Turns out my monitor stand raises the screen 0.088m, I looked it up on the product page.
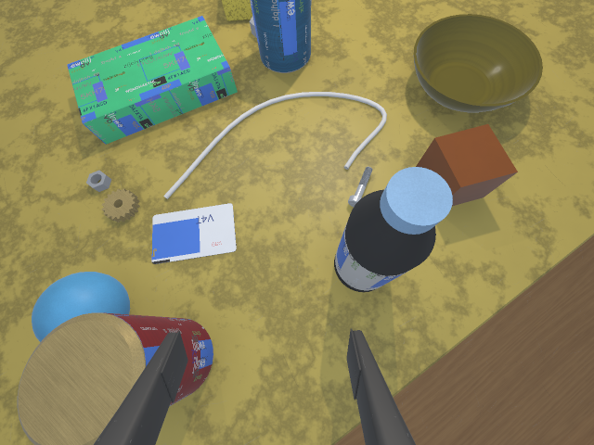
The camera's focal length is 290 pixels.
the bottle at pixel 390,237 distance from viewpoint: 0.152m.
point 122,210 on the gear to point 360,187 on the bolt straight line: 0.25m.
